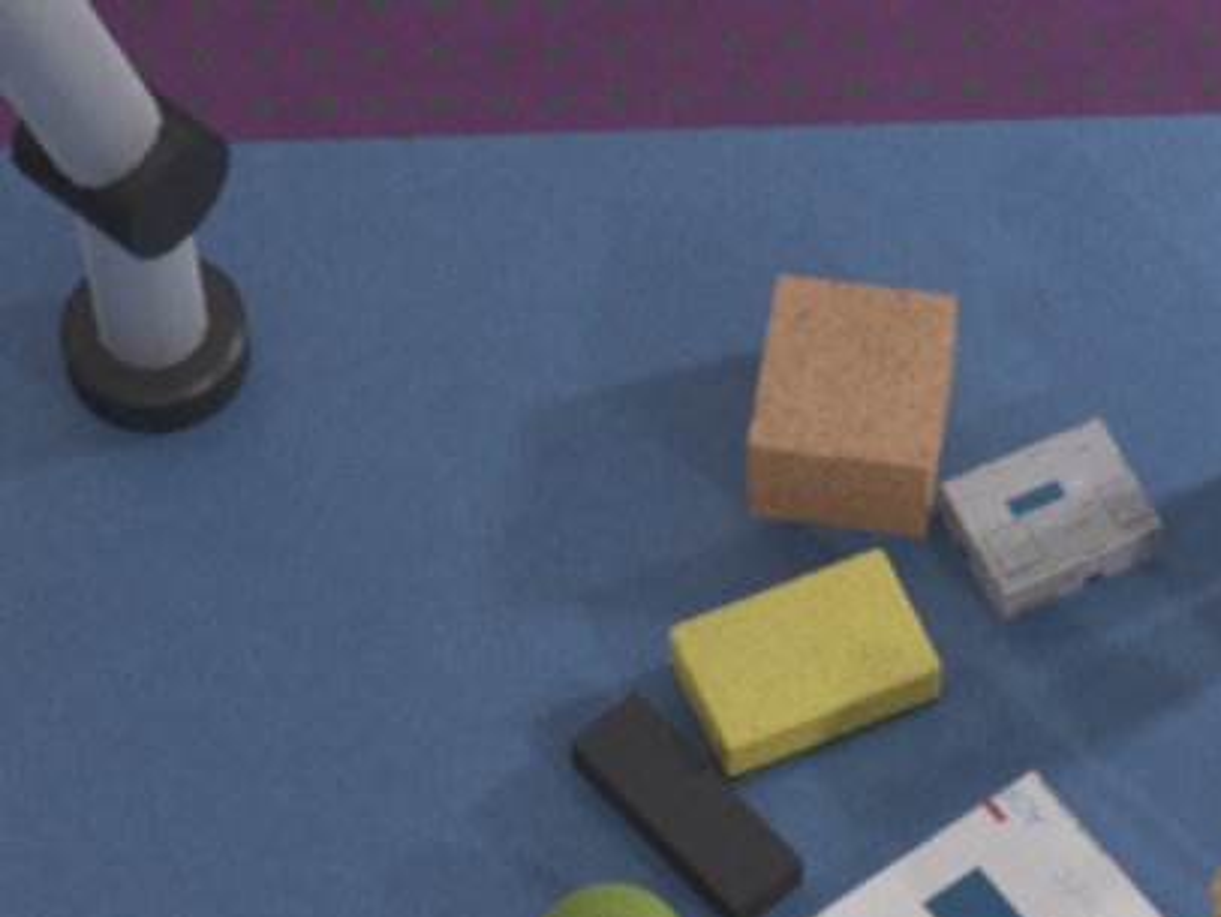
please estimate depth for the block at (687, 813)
300 centimeters.
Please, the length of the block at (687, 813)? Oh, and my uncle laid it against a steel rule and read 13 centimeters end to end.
13 centimeters.
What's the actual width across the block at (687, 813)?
5 centimeters.
